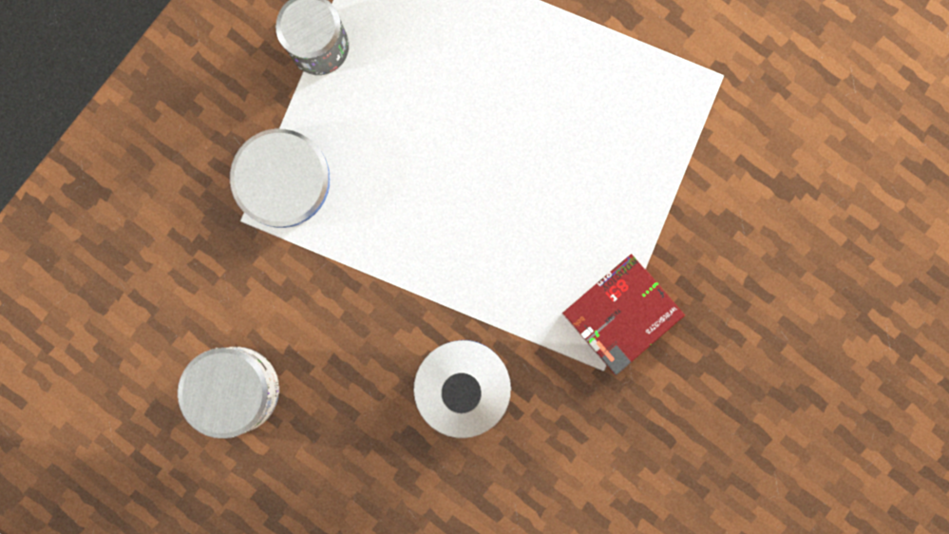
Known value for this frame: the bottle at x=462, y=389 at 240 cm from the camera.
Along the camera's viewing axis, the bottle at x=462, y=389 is 240 cm out.
